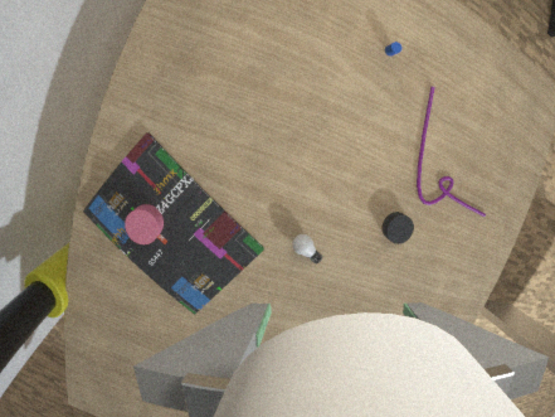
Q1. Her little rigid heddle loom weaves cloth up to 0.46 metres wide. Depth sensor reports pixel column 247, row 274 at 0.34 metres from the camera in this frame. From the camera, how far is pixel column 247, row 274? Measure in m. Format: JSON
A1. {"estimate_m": 0.34}

